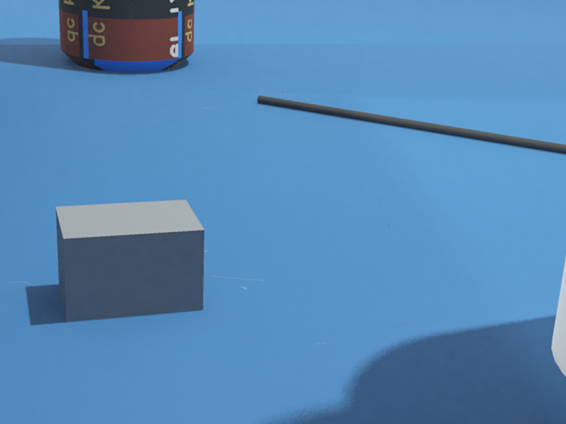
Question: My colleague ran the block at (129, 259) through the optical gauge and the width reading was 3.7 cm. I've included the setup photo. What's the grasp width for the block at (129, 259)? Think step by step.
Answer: True span = 3.7 cm (from the question)
Answer: 3.7 cm
